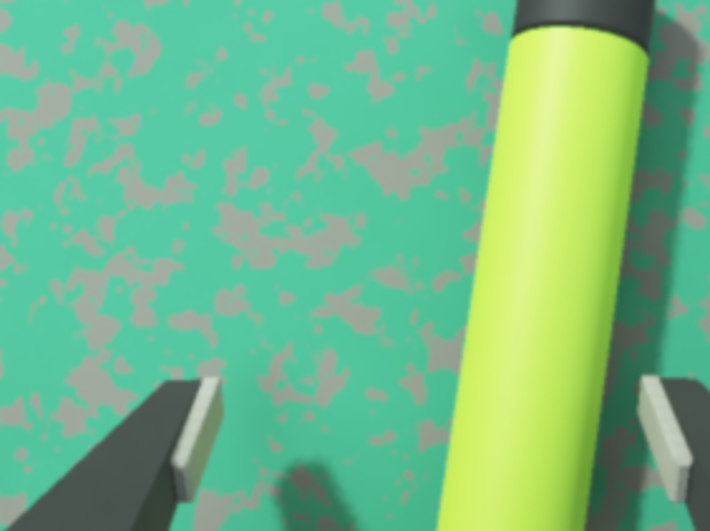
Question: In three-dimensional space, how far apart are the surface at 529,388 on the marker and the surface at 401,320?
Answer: 26 millimetres

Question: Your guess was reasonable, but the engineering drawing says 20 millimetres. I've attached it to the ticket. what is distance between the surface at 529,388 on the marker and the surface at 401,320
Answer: 20 millimetres

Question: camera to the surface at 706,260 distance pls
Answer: 95 millimetres

